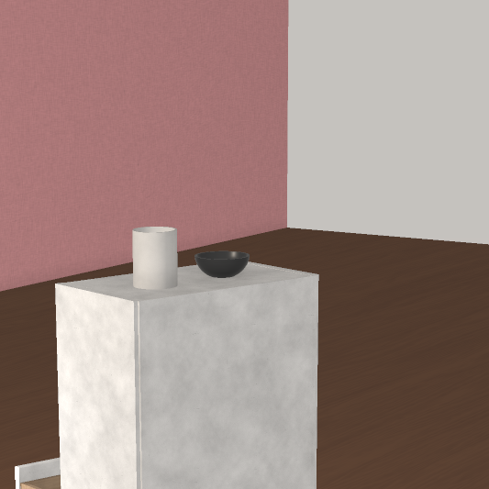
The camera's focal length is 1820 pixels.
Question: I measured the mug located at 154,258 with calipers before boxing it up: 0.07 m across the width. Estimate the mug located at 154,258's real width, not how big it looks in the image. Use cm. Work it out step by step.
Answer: Real span ≈ 7.0 cm, as given
So the width is 7.0 cm.
